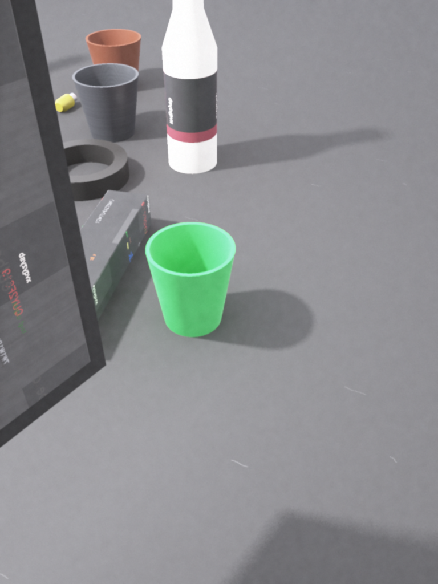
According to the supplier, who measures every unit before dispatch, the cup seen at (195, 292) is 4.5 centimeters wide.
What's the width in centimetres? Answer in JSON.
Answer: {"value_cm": 4.5}
